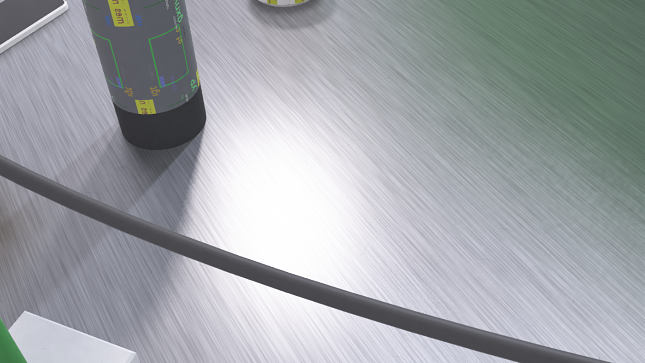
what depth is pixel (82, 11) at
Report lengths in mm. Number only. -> 789
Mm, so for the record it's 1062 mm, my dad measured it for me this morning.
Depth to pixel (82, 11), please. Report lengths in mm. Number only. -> 1062
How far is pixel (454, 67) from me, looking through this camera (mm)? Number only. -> 937
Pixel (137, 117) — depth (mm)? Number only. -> 811
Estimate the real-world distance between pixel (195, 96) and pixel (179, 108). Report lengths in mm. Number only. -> 26
